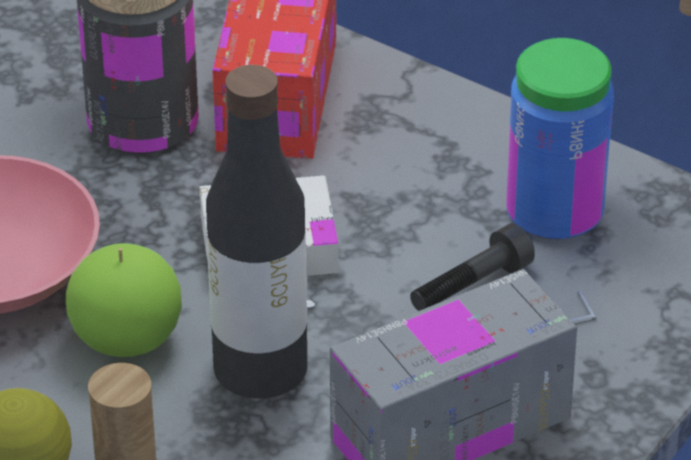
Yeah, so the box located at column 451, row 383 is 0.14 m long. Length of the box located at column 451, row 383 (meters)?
0.14 m.
